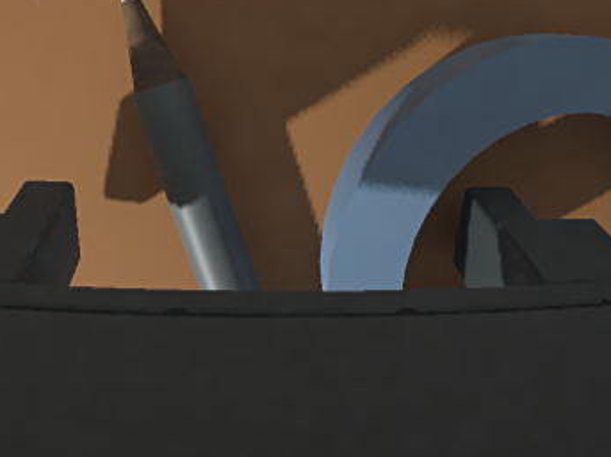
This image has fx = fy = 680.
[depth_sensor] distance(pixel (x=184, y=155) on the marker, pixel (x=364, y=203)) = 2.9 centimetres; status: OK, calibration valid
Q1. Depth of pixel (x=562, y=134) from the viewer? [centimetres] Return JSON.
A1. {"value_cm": 11.5}

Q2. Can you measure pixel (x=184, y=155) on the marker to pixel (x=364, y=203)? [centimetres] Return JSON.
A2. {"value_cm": 2.9}

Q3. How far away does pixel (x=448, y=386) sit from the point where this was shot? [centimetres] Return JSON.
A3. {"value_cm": 6.2}

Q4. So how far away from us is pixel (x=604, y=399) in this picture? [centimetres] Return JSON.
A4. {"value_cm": 6.1}

